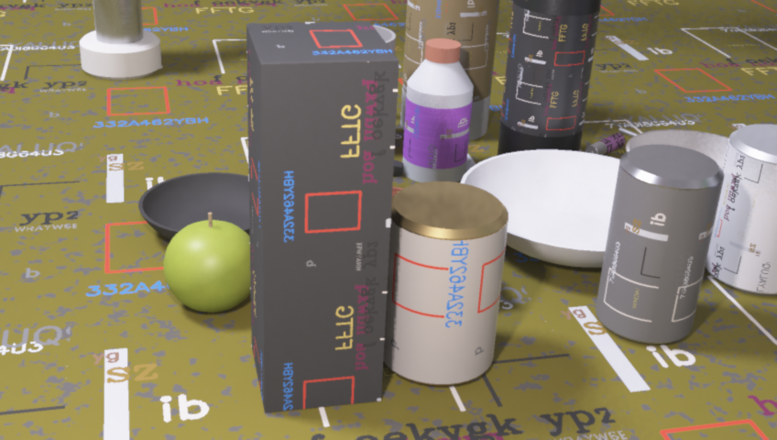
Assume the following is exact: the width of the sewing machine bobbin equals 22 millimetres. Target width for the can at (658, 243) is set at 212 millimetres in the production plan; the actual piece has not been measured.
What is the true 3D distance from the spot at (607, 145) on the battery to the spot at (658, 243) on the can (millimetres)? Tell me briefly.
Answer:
Approximately 336 millimetres.
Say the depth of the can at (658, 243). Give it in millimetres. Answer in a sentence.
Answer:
I'd estimate 644 millimetres.
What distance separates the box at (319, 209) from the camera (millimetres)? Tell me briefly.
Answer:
544 millimetres from the camera.
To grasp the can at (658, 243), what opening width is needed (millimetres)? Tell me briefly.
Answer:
Something like 64 millimetres.
